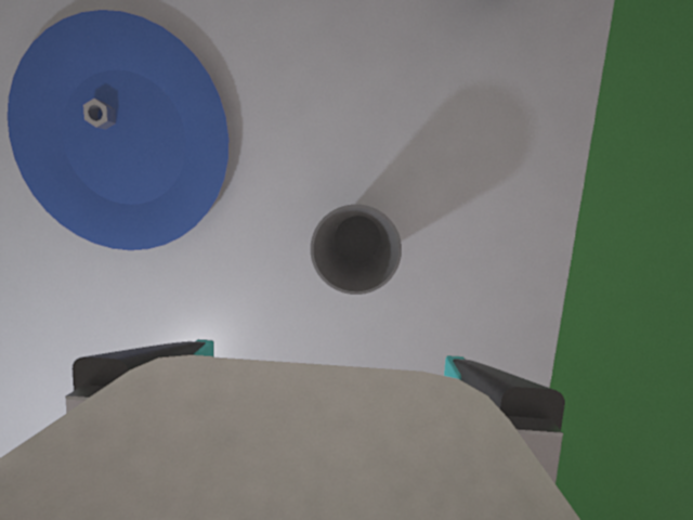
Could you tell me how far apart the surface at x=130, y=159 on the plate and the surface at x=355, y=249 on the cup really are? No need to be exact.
I get 0.28 m.

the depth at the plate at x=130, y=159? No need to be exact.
That's 0.39 m.

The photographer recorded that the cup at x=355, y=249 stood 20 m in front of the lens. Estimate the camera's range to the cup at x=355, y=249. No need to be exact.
20 m can't be right. It looks like about 0.39 m.

